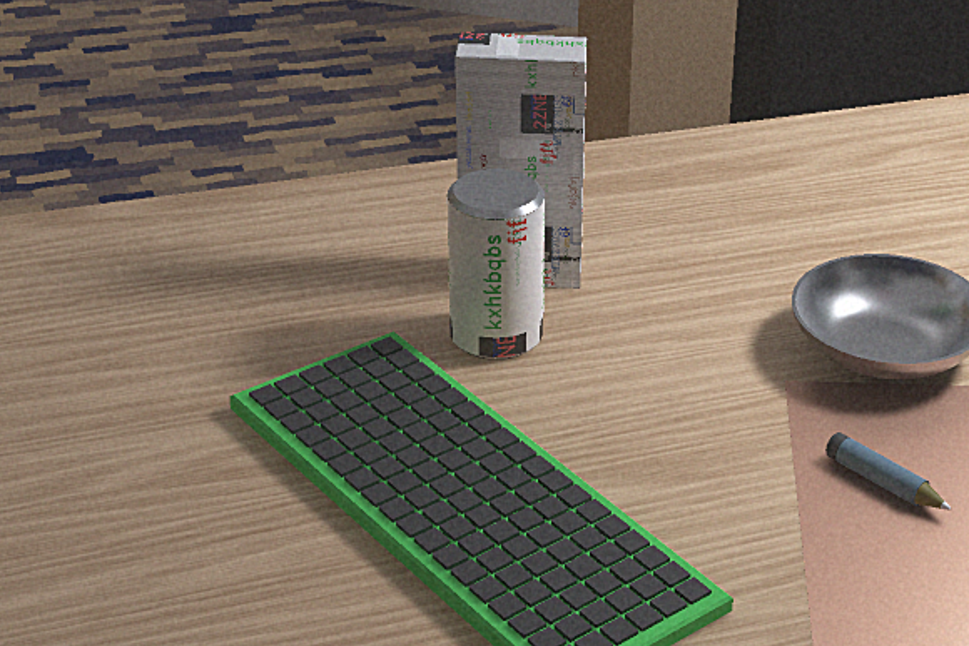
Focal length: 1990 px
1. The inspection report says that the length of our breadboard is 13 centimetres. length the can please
I make the can about 13 centimetres.
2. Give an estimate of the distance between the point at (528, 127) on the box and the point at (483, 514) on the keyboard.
Looks like 31 centimetres.
